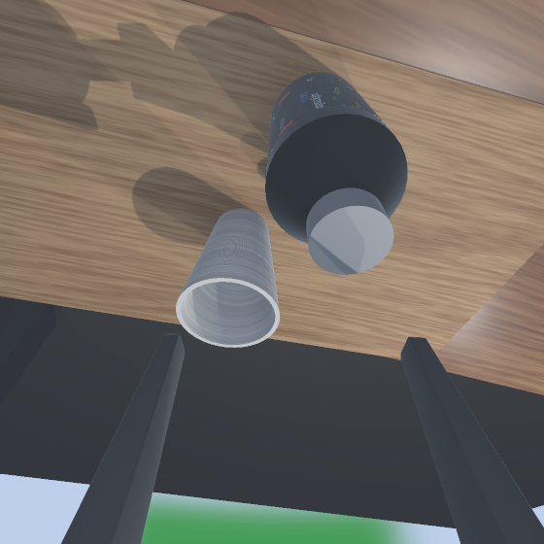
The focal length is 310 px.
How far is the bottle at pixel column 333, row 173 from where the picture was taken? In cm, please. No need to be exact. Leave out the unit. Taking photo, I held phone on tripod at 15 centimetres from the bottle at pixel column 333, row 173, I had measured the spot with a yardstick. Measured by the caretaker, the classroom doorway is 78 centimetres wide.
15
